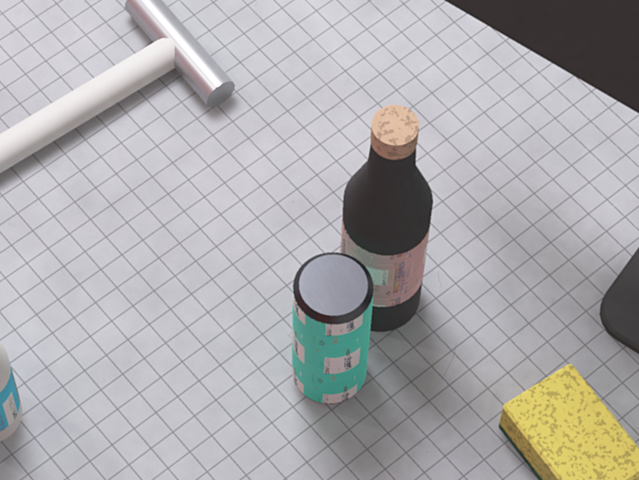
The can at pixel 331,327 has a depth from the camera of 1.29 meters.
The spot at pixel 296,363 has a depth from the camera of 1.37 meters.
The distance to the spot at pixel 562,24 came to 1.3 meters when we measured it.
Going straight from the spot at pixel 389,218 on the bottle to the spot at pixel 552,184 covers 0.23 meters.
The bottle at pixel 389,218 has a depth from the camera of 1.27 meters.
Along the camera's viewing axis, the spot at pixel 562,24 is 1.3 meters out.
